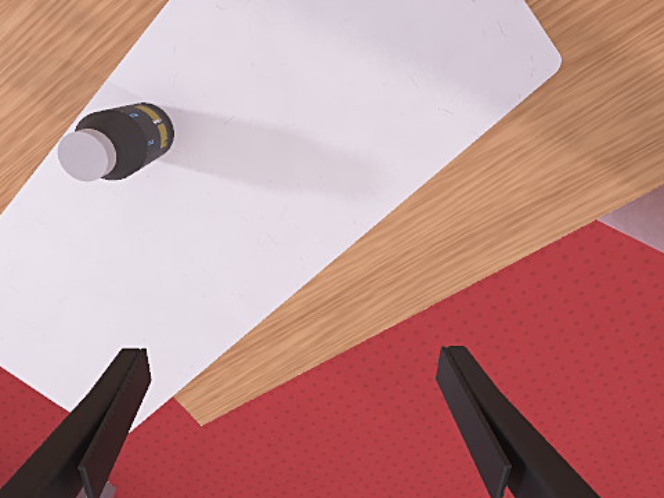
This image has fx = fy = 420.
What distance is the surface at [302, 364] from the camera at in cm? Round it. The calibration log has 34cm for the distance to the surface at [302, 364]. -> 34cm
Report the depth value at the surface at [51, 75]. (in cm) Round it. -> ~24cm
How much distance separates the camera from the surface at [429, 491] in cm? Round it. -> ~112cm
